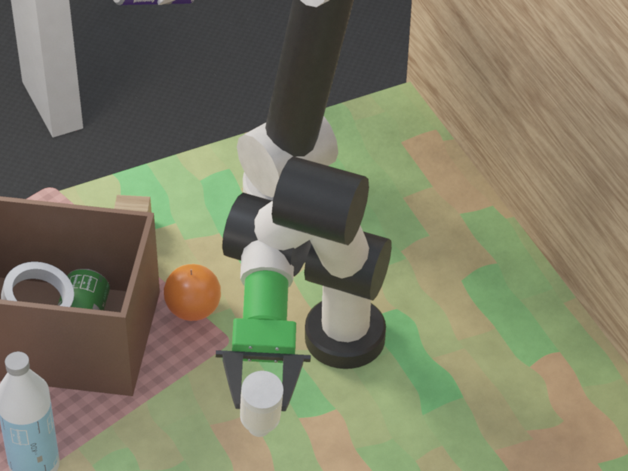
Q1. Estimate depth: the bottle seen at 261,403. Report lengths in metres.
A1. Looks like 2.17m.

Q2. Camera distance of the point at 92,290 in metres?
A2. That's 2.56m.

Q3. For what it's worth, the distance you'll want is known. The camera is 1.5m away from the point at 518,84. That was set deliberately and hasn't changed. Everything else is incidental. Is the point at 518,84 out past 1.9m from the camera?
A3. No.

